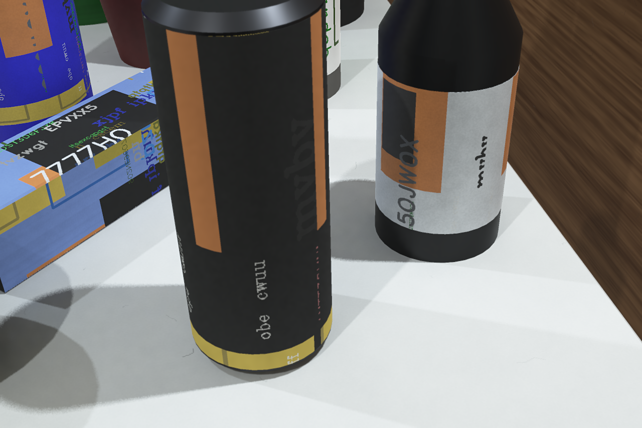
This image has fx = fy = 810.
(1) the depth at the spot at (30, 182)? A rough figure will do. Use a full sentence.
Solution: The spot at (30, 182) is at a depth of 33 cm.
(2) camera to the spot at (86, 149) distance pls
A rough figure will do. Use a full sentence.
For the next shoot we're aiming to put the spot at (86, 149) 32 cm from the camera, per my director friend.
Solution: The camera is separated from the spot at (86, 149) by 35 cm.
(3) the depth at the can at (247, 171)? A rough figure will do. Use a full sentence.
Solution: The camera depth at the can at (247, 171) is 24 cm.
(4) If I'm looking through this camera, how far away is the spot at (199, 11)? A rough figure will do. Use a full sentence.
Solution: Relative to the camera, the spot at (199, 11) sits at a depth of 21 cm.
